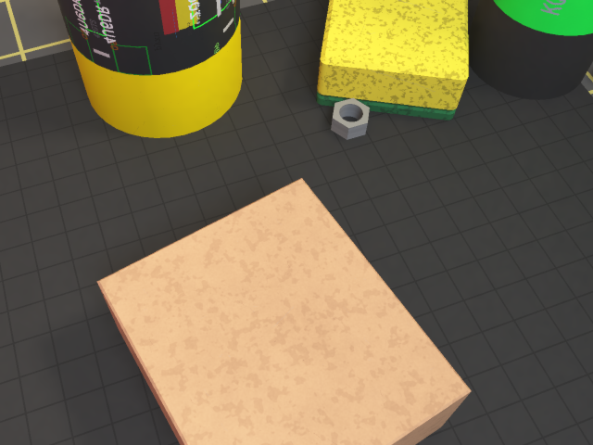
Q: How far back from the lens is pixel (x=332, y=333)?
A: Approx. 21.2 centimetres
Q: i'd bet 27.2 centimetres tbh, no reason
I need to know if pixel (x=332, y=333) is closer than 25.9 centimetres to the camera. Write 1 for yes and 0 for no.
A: 1
